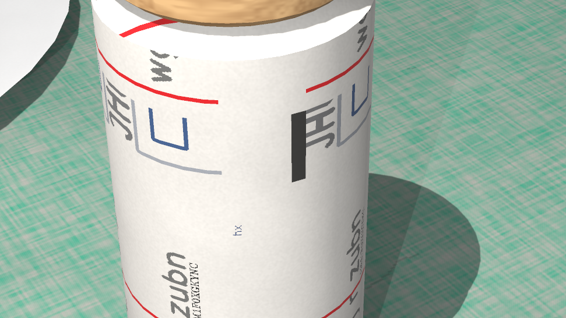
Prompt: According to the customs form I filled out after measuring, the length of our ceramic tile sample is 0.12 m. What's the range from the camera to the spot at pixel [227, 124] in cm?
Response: Approximately 25.6 cm

